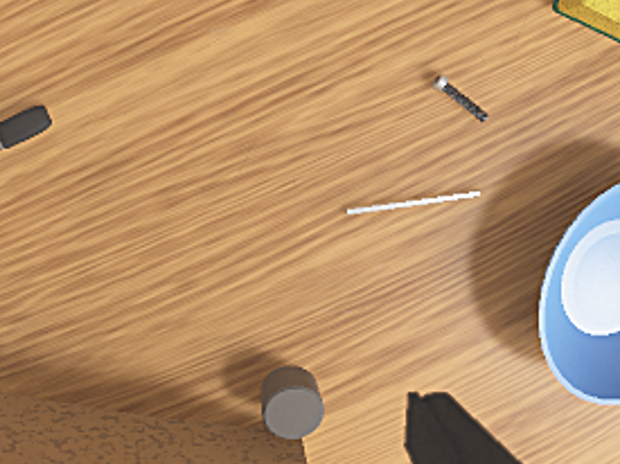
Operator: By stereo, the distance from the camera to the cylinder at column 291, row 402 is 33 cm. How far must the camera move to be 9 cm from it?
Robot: 24 cm.
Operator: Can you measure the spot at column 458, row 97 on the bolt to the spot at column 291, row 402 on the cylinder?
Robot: 17.2 cm.
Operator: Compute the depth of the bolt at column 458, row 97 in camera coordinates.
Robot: 32.9 cm.
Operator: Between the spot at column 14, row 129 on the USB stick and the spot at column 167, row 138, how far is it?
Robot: 7.7 cm.
